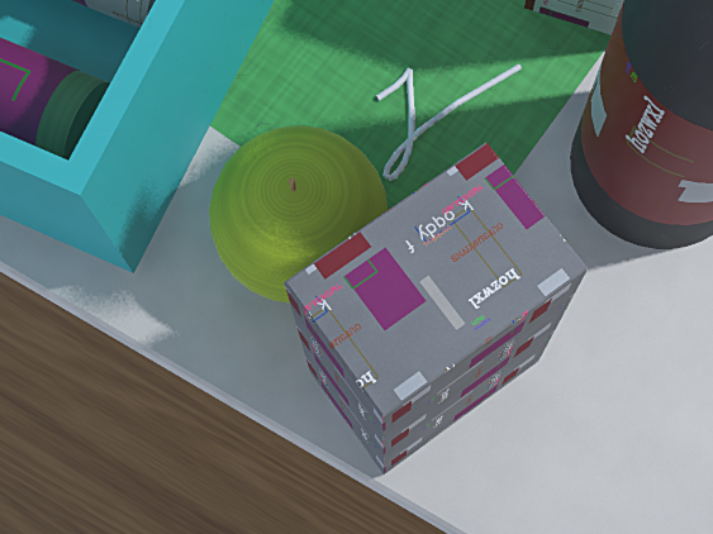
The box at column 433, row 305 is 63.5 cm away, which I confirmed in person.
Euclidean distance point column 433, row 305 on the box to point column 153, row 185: 27 cm
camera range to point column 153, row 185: 83.9 cm
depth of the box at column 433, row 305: 63.5 cm
